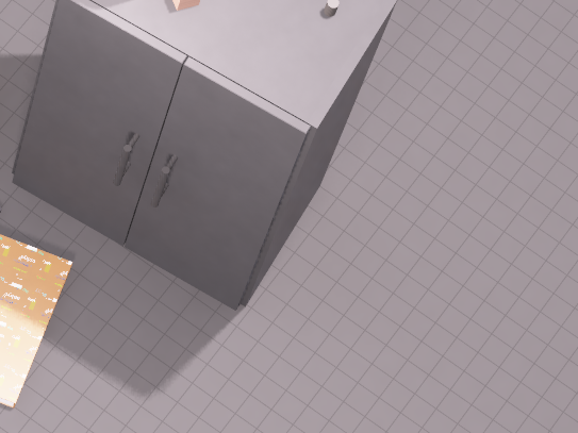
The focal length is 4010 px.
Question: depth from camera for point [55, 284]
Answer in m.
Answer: 5.67 m

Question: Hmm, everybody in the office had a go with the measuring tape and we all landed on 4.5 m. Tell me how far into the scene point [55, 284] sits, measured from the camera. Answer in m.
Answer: 4.5 m

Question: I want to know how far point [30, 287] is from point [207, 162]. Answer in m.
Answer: 0.32 m

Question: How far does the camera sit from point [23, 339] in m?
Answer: 4.46 m

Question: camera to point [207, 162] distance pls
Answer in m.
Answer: 4.29 m

